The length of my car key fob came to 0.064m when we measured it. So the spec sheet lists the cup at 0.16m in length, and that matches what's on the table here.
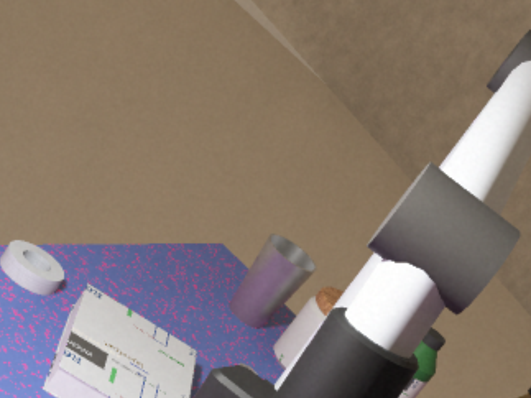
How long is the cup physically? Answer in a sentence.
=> Along its longest axis, the cup measures 0.16m.
